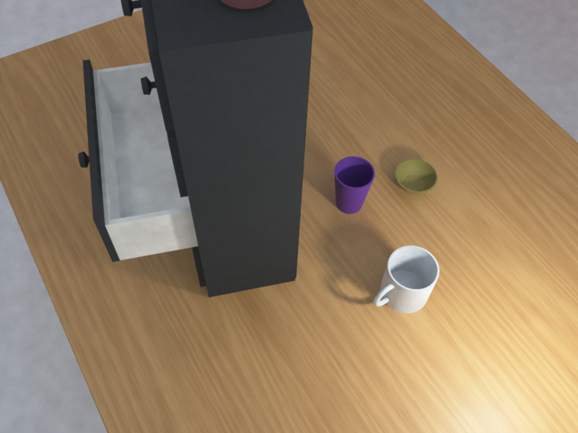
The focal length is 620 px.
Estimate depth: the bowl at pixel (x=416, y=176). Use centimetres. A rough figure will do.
130 cm
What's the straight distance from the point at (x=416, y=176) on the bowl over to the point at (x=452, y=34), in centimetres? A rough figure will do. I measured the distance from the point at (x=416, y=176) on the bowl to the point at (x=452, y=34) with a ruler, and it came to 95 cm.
95 cm
